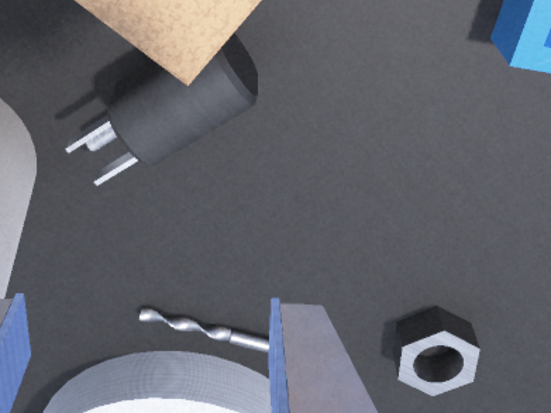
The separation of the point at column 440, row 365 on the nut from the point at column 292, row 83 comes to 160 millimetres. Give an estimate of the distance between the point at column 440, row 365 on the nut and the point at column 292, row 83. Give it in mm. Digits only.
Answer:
160
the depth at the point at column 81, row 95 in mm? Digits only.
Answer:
325
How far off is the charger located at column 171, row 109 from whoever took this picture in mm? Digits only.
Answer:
285
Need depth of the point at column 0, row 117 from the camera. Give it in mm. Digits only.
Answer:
314
